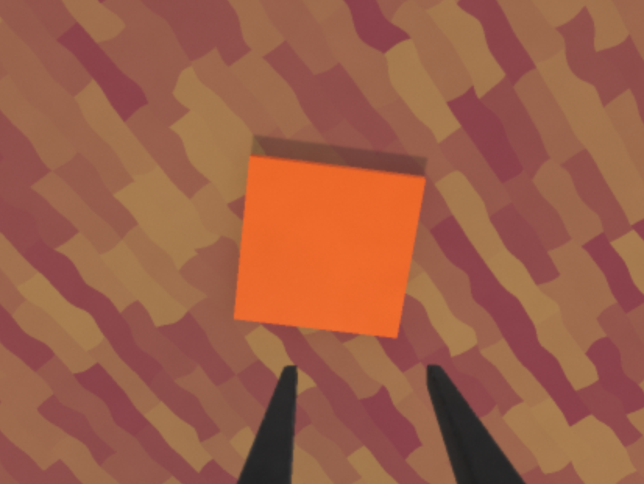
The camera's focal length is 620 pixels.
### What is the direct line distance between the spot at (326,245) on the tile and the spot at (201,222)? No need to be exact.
~4 cm

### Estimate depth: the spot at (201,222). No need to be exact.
~21 cm

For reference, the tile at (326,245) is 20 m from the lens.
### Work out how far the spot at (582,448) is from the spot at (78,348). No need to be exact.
~19 cm

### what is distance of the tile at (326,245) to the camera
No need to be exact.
It looks closer to 20 cm, so I'd double-check that 20 m.

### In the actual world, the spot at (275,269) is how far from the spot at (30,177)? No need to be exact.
~8 cm

